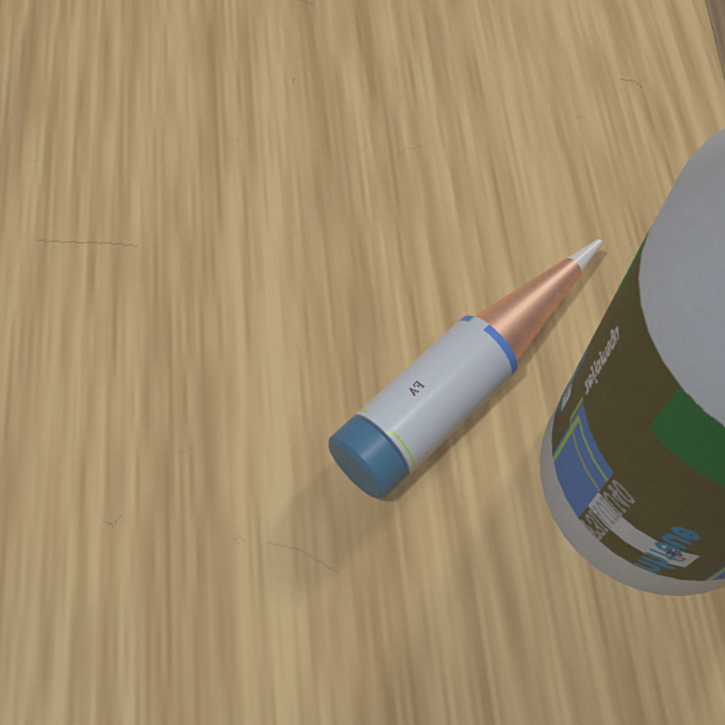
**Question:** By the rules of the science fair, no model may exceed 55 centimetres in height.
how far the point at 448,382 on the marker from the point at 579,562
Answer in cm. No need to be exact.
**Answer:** ~5 centimetres.

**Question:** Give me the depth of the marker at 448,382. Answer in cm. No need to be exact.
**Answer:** ~23 centimetres.

